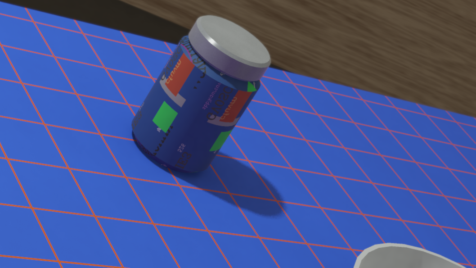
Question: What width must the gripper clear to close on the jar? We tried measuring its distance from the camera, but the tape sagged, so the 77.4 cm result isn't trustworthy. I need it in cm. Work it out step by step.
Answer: Distance from the camera ~ 83.9 cm
Edge pixels: (161, 72), (239, 118)
Size in the image = sqrt((239 - 161)**2 + (118 - 72)**2) = 91 px
Focal length ~ 1260 px
Actual size = distance from the camera * size in the image / focal length = 83.9 * 91 / 1260 = 6.1 cm
